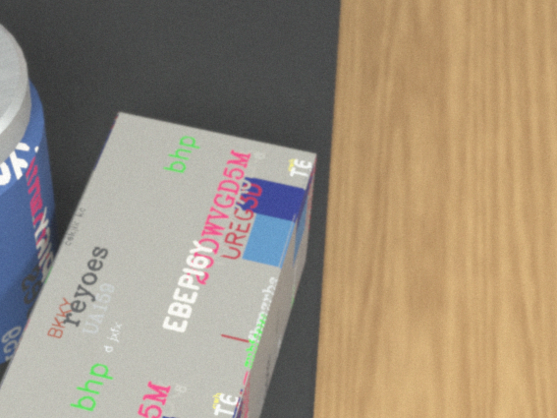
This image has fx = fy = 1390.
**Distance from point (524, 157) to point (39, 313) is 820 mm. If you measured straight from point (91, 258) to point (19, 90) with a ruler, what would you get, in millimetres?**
39 mm

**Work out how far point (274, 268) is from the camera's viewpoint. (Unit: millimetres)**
289 mm

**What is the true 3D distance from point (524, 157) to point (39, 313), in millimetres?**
820 mm

